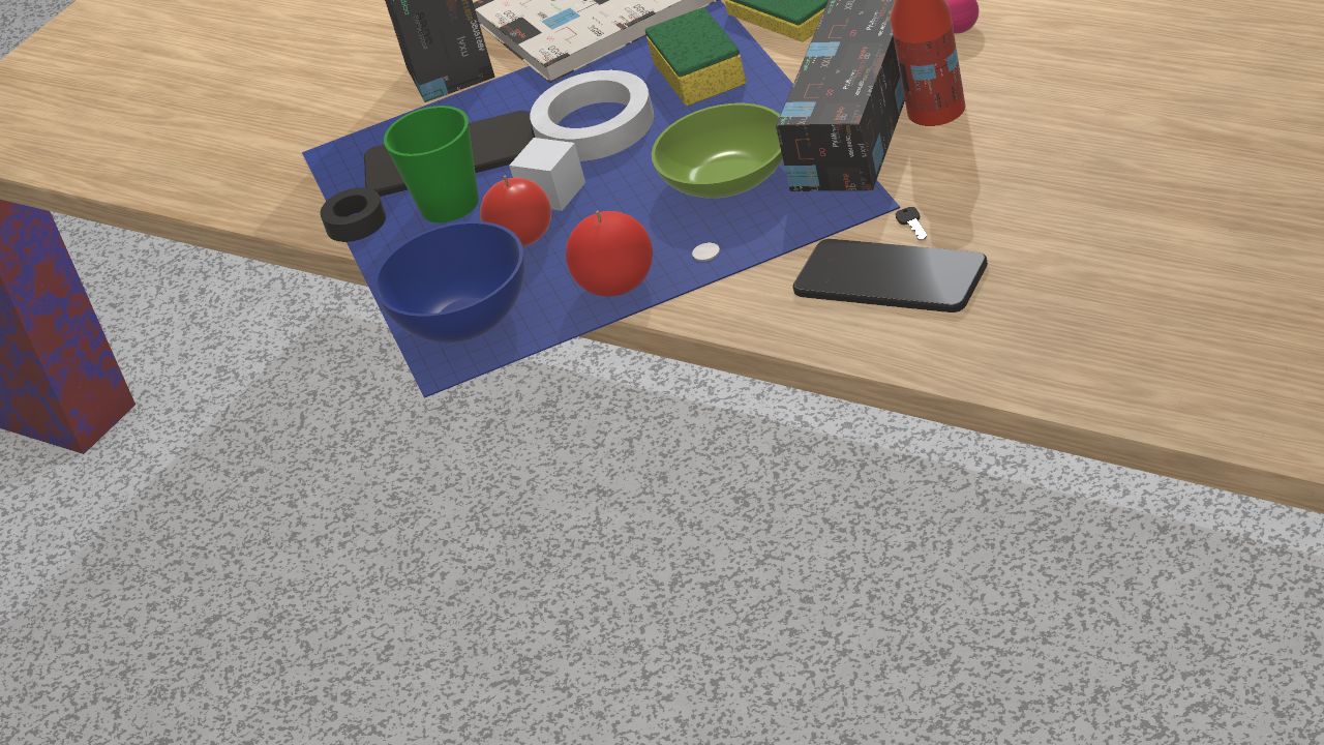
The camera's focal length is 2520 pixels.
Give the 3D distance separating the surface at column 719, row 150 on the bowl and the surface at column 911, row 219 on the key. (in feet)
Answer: About 0.7 feet.
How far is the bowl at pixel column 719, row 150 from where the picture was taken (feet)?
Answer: About 7.2 feet.
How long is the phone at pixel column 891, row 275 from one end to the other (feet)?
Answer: About 0.5 feet.
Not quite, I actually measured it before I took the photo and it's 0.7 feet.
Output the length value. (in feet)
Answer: 0.7 feet.
